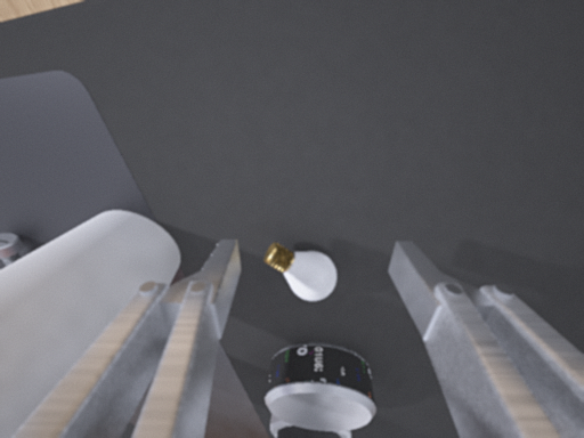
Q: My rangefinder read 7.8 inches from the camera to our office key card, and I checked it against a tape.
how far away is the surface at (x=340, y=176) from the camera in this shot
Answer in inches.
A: 4.3
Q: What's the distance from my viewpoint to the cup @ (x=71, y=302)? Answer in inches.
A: 3.4
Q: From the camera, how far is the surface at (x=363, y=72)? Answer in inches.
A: 3.4
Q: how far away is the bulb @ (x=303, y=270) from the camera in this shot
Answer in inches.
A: 4.6
